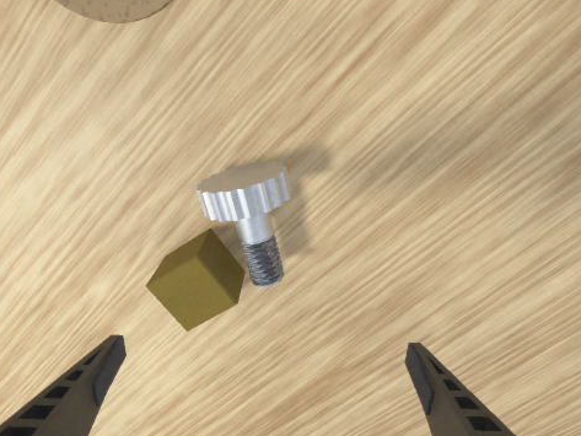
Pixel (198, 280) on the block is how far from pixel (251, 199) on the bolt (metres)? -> 0.061 metres.
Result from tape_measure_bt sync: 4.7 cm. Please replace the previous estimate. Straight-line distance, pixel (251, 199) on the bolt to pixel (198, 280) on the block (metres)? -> 0.047 metres.
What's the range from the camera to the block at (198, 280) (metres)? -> 0.16 metres.
